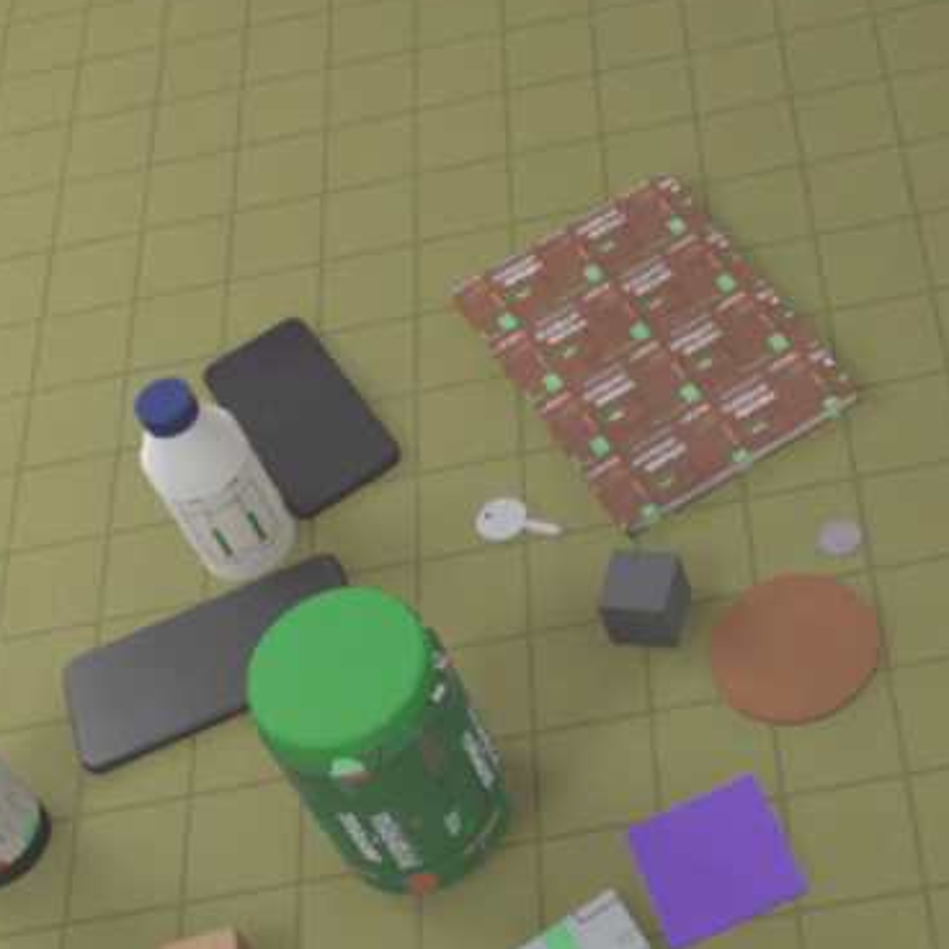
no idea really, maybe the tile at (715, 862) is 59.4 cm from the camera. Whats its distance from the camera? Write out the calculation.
Actual span: about 6.6 cm
Endpoints: (651, 891), (780, 832)
Span in the image = sqrt((780 - 651)^2 + (891 - 832)^2) = 142 px
Focal length: about 2180 px
Depth = focal length * actual span / span in the image = 2180 * 6.6 / 142 = 101.3 cm
